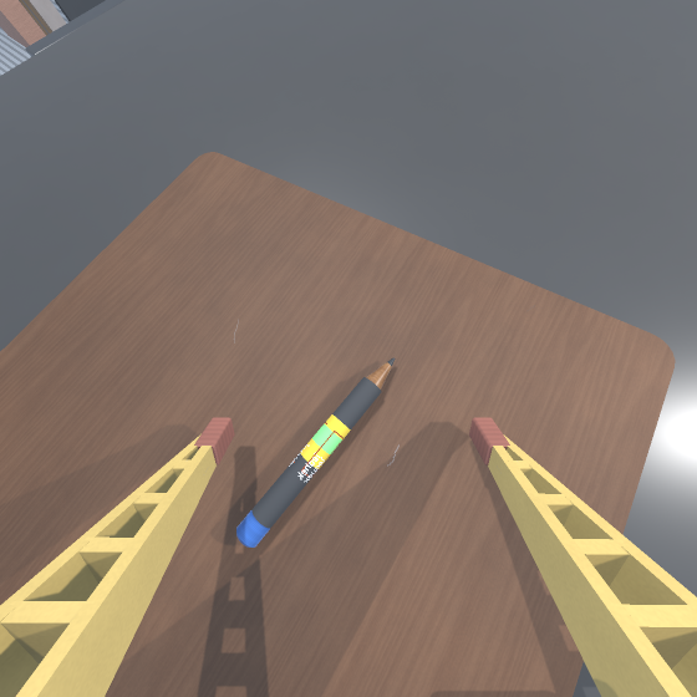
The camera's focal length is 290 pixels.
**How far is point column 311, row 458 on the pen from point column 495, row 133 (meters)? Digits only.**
0.225

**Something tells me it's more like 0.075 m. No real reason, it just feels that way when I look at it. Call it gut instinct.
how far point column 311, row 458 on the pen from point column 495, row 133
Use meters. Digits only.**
0.225

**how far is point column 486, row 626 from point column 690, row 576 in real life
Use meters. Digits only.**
0.076

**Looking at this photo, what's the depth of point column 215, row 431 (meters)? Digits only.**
0.111

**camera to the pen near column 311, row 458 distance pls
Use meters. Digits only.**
0.119

